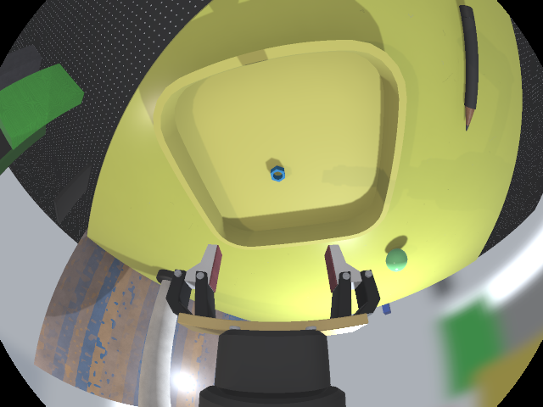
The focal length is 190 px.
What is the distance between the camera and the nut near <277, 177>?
around 18 cm

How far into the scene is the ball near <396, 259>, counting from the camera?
around 24.8 cm

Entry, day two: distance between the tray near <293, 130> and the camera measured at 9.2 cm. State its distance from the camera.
9.2 cm

